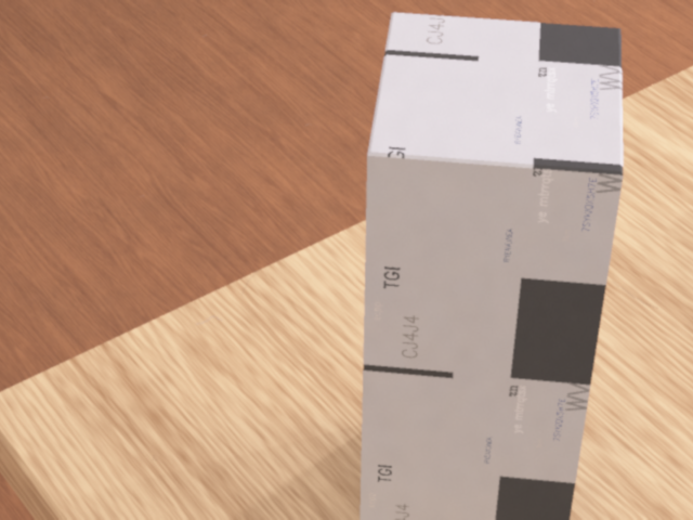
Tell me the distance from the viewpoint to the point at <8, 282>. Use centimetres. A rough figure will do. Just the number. 165
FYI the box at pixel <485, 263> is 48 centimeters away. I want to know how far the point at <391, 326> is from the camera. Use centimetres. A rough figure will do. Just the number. 50
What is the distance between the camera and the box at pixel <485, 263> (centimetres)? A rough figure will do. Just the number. 48
